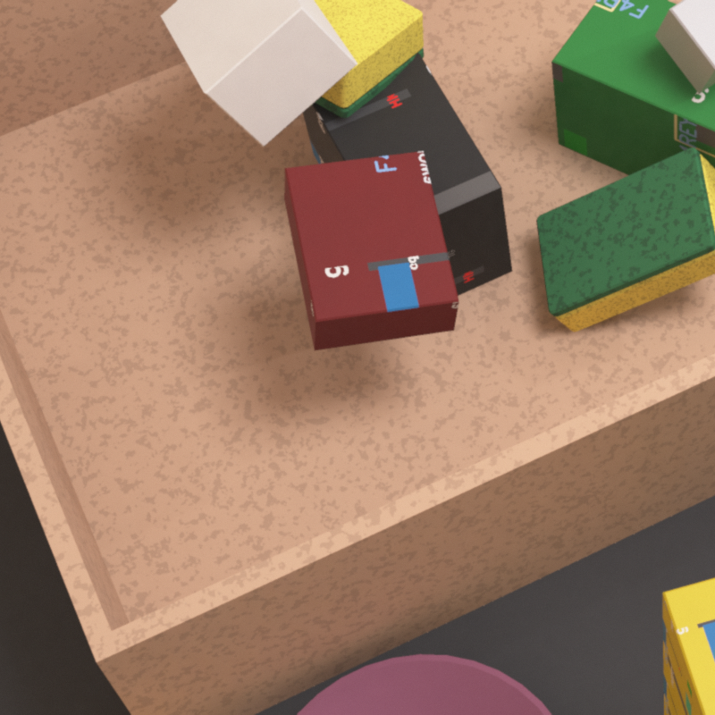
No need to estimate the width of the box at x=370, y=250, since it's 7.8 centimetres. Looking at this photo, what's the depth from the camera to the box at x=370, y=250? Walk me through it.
Actual span ~ 7.8 cm (your figure)
Edge pixels: (297, 263), (442, 235)
Span in pixels = sqrt((442 - 297)**2 + (263 - 235)**2) = 148 px
Focal length ~ 1940 px
Depth = focal length * actual span / span in pixels = 1940 * 7.8 / 148 = 102.2 cm
